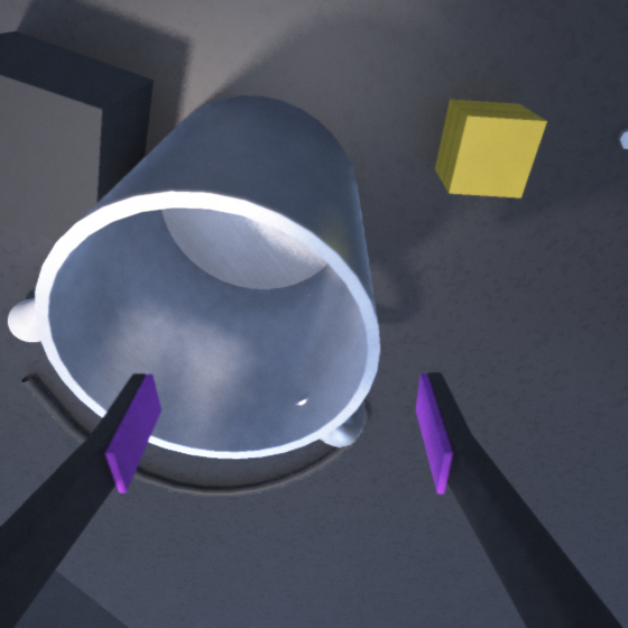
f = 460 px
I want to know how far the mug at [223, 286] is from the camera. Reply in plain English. Approximately 208 millimetres.
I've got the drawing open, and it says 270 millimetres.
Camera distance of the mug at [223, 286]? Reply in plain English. It's 270 millimetres away.
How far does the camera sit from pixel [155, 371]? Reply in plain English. Depth: 198 millimetres.
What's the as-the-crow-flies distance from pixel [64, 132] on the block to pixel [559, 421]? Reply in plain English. Straight line: 364 millimetres.
